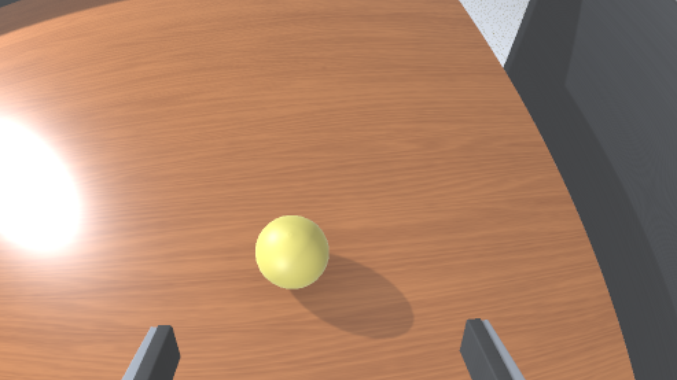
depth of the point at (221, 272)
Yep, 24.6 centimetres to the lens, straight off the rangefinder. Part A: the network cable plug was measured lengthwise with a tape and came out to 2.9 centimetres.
24.6 centimetres.

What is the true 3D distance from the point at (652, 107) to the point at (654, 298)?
Approximately 25.3 centimetres.

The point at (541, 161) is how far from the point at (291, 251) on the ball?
Approximately 22.5 centimetres.

